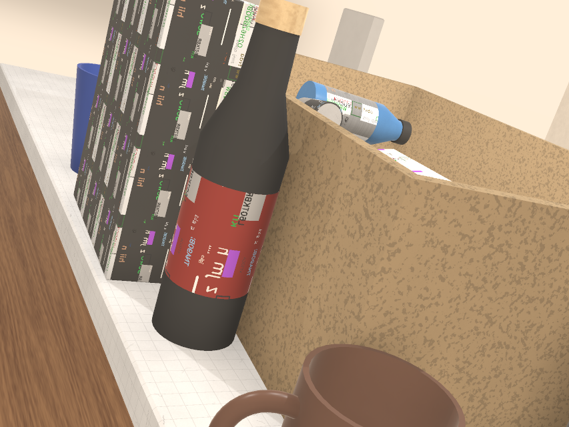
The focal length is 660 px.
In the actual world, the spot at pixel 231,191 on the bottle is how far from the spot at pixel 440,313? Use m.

~0.145 metres.

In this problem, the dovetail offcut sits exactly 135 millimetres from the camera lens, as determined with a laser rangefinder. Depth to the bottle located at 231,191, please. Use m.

~0.412 metres.

